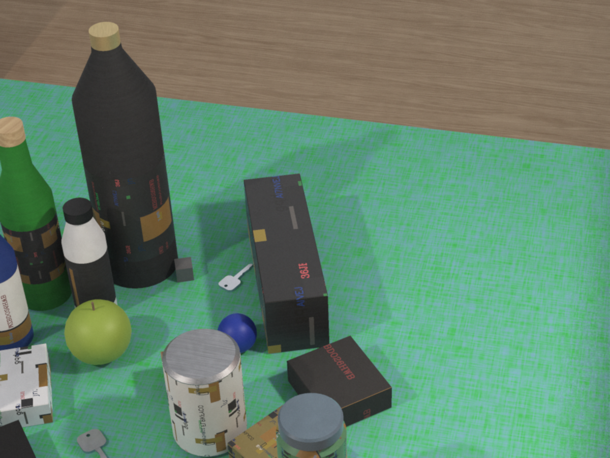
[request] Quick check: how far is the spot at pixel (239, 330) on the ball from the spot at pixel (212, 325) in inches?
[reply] 3 inches
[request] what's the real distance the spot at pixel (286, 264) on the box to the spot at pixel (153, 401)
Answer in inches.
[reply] 8 inches
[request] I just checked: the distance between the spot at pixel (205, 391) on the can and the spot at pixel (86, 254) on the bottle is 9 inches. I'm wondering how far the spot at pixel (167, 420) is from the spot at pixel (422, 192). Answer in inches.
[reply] 17 inches
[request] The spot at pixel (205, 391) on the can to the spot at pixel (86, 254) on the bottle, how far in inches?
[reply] 9 inches
